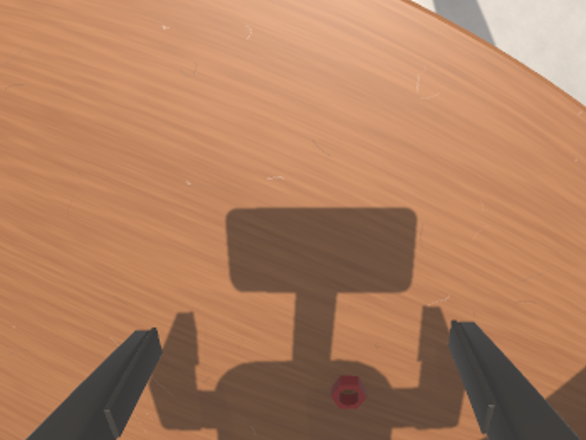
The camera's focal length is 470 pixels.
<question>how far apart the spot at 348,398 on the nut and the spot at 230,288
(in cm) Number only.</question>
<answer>6.9</answer>
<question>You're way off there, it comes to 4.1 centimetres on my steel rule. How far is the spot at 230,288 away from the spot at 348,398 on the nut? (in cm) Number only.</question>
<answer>4.1</answer>
